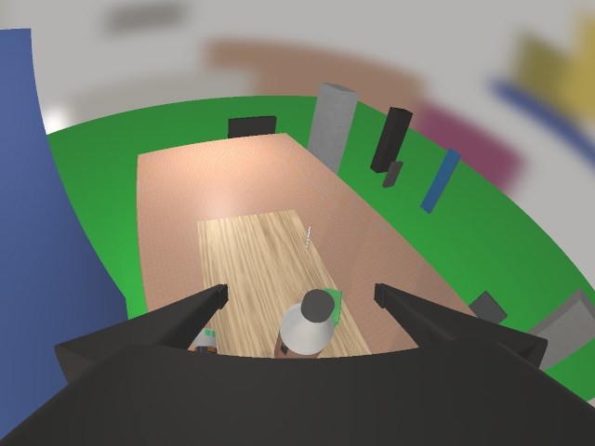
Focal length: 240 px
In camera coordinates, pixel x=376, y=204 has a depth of 82 inches.
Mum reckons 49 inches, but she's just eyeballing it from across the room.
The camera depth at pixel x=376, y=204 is 82 inches.
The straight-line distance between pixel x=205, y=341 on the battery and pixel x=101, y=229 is 65.5 inches.
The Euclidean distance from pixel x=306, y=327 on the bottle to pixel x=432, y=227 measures 84.4 inches.
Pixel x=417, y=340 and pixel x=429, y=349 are 2.3 inches apart.
